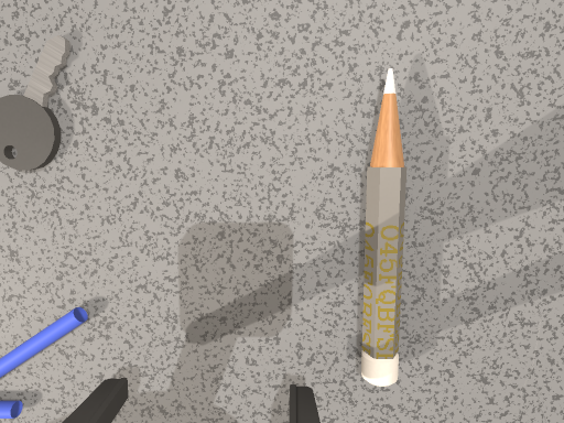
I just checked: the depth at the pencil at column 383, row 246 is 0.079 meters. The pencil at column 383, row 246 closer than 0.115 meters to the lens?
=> Yep
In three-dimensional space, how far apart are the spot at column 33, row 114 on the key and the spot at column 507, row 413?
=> About 0.133 meters
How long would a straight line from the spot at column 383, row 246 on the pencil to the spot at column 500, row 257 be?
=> About 0.029 meters
